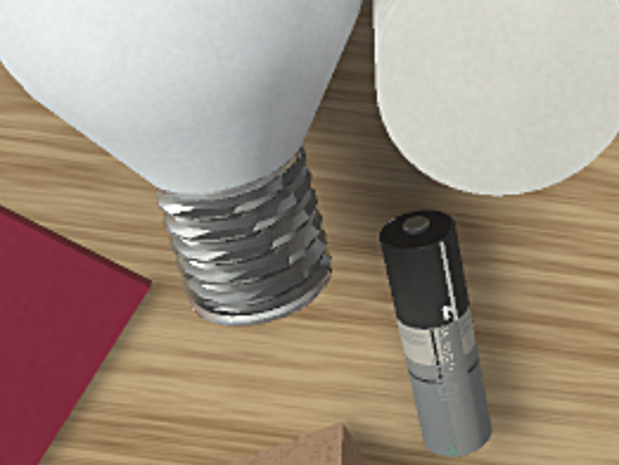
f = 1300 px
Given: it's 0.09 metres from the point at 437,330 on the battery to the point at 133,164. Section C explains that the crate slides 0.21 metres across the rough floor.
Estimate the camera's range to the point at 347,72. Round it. The range from the camera to the point at 347,72 is 0.28 metres.
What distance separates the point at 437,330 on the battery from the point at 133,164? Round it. The segment joining the point at 437,330 on the battery and the point at 133,164 has a length of 0.09 metres.
